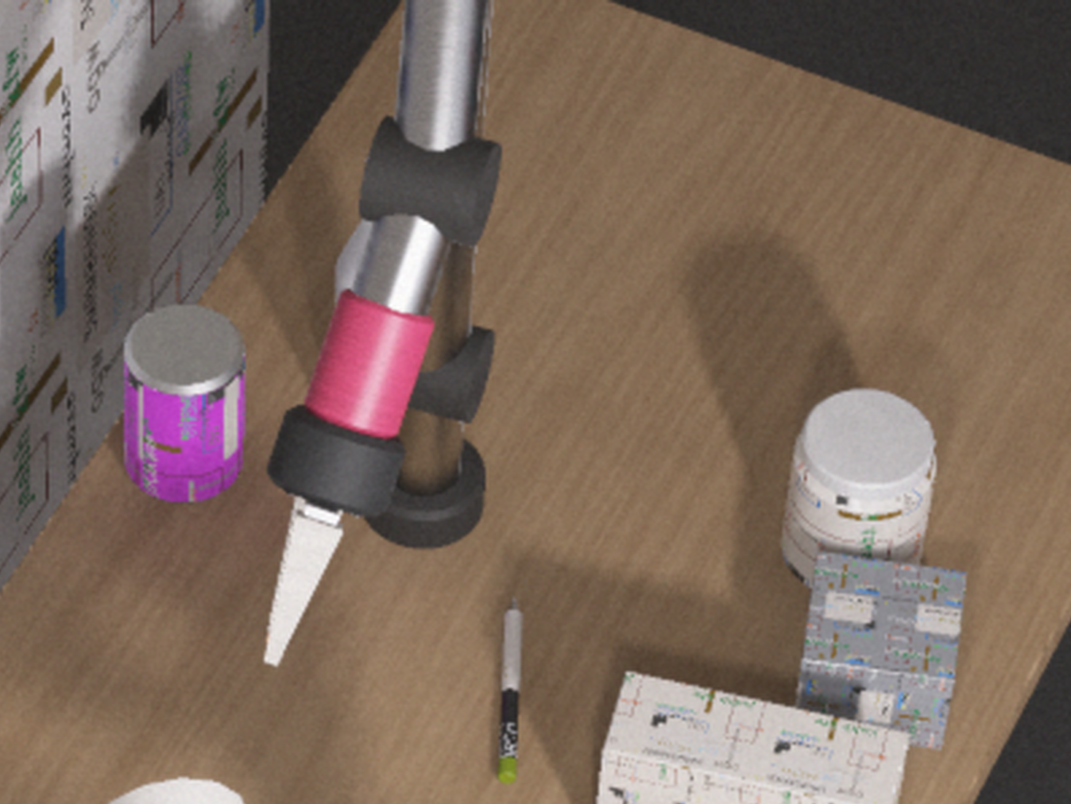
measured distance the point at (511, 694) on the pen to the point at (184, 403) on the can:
0.27 m.
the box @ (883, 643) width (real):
0.09 m.
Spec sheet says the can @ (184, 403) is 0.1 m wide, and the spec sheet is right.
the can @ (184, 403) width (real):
0.1 m.
